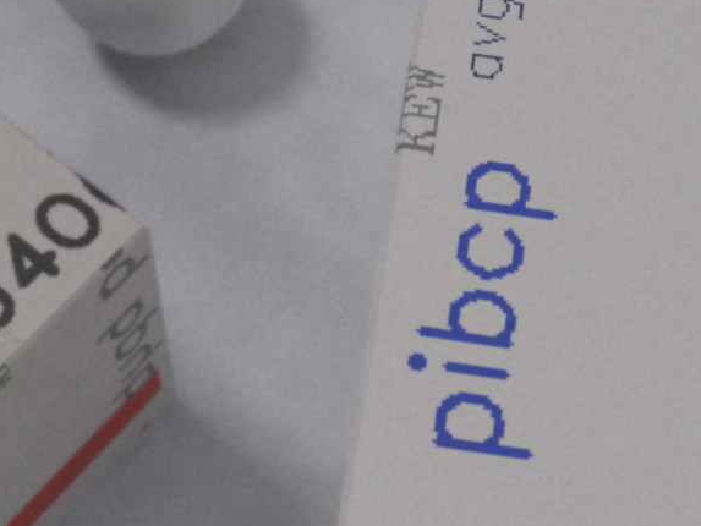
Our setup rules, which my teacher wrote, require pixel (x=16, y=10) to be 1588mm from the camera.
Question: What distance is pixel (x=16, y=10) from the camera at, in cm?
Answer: Around 38.5cm

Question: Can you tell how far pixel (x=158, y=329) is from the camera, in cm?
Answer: Around 30.7cm

